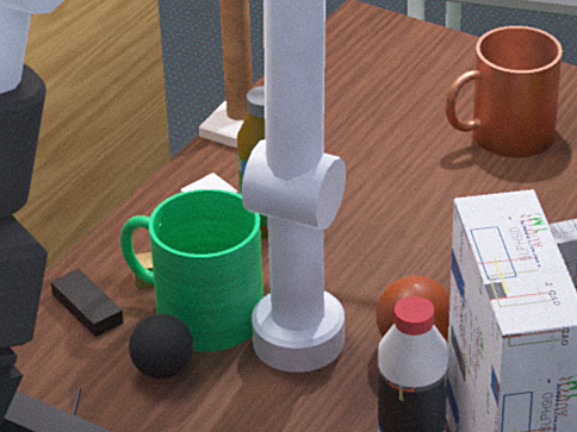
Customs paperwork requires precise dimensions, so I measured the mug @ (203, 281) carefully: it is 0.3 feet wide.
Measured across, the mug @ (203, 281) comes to 0.3 feet.
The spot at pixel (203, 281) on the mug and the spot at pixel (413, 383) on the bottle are 0.6 feet apart.
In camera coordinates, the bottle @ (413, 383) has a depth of 3.9 feet.
